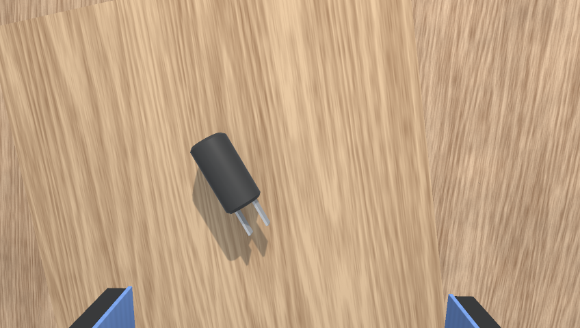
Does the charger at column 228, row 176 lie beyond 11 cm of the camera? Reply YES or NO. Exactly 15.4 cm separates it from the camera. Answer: YES.
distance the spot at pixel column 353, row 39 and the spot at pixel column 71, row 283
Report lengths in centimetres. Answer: 19.7
